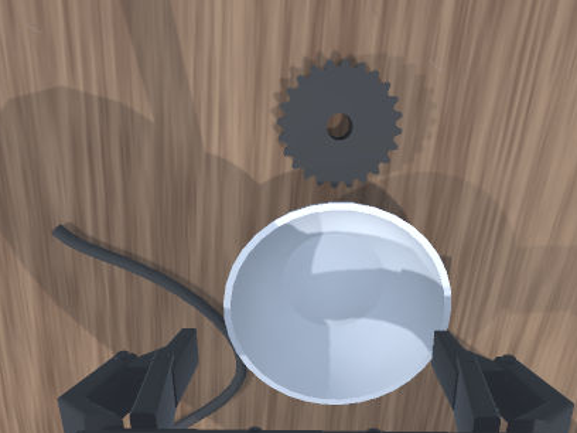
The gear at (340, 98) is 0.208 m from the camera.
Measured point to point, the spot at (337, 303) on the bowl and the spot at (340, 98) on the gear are 0.132 m apart.
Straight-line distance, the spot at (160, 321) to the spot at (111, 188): 0.097 m.
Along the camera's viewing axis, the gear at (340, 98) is 0.208 m out.
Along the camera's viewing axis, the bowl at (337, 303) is 0.259 m out.
